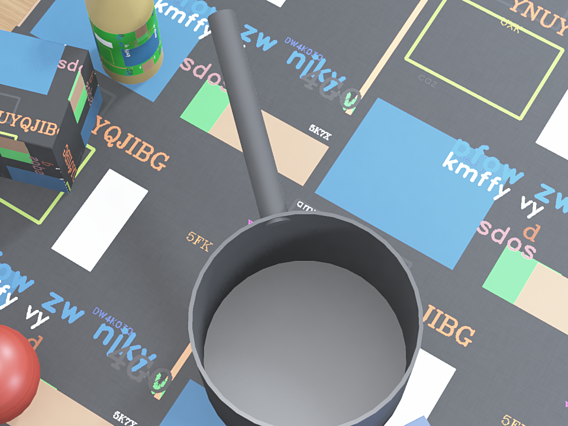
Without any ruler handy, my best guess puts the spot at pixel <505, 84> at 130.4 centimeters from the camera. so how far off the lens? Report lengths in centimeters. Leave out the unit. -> 115.3
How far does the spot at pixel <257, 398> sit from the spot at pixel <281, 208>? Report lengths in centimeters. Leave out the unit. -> 15.2
